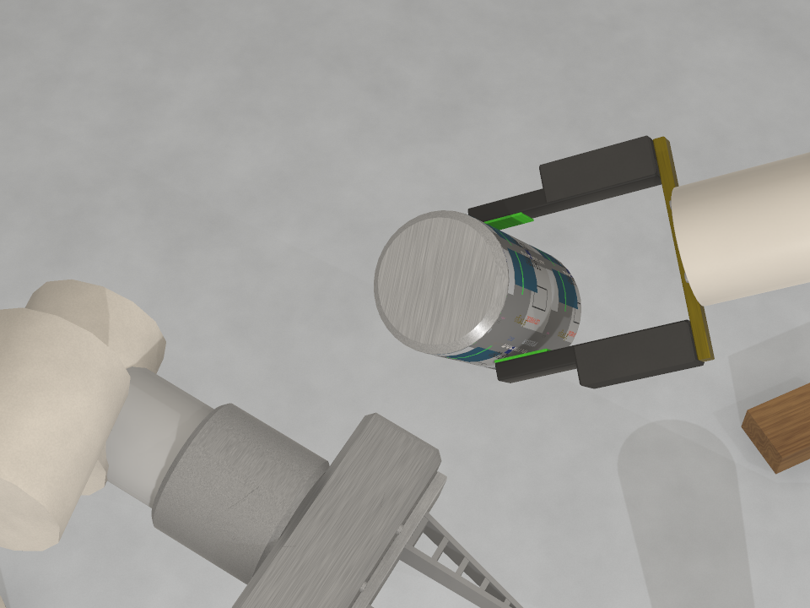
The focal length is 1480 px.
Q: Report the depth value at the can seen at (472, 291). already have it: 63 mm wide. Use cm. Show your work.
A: Real size = 6.3 cm (given)
Opposite edges: (461, 361), (494, 228)
Size in the image = √((494 - 461)² + (361 - 228)²) = 137 px
Depth = focal length × real size / size in the image = 1480 × 6.3 / 137 = 68.1 cm
